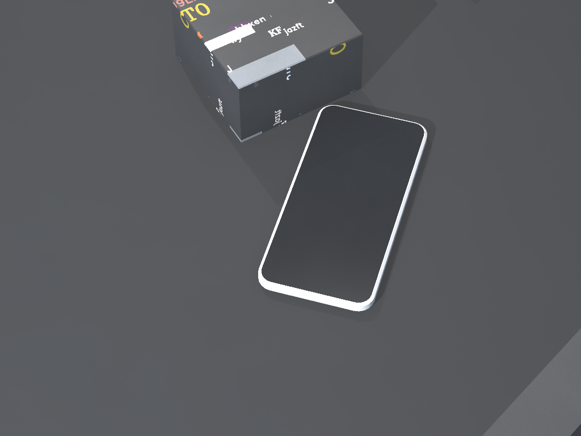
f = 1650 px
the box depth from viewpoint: 43.2 in
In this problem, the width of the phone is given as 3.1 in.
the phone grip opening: 3.1 in
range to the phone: 43.6 in
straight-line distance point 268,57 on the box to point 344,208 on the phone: 4.6 in
